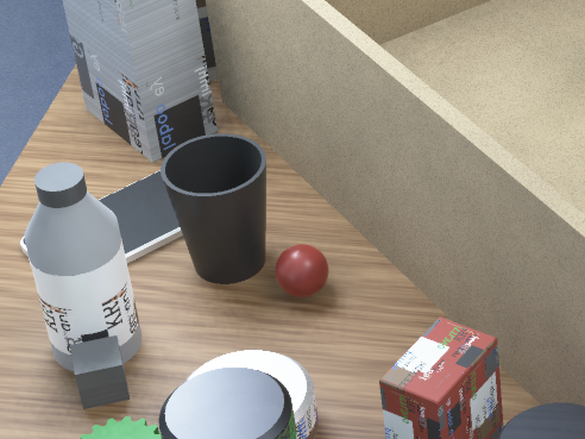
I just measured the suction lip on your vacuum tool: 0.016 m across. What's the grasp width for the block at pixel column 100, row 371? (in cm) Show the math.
Depth ≈ 127.0 cm
Opposite edges: (75, 377), (123, 367)
Size in the image = √((123 − 75)² + (377 − 367)²) = 49 px
Focal length ≈ 2020 px
Actual size = depth × size in the image / focal length = 127.0 × 49 / 2020 = 3.1 cm
